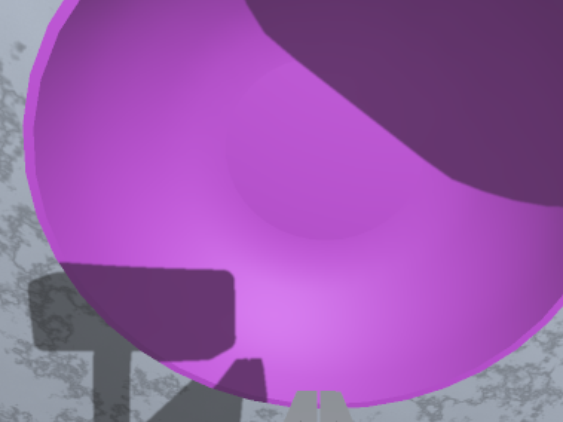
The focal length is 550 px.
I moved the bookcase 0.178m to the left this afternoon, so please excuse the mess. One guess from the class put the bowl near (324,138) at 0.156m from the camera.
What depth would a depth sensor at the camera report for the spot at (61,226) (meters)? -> 0.186m
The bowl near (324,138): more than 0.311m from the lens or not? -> No
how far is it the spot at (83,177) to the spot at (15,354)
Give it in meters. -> 0.139m
